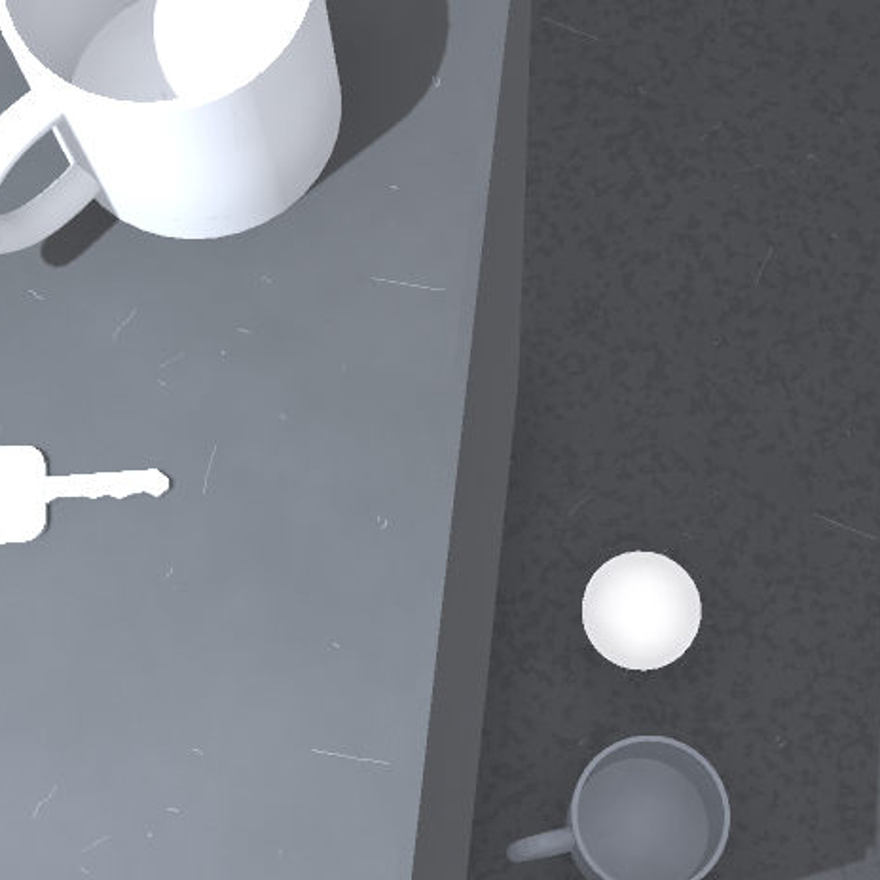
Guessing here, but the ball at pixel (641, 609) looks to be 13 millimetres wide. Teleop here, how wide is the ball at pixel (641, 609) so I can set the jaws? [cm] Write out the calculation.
Distance: about 105.6 cm
Edge pixels: (583, 610), (700, 610)
Span in the image = 700 - 583 = 117 px
Focal length: about 1860 px
Real span = distance * span in the image / focal length = 105.6 * 117 / 1860 = 6.6 cm
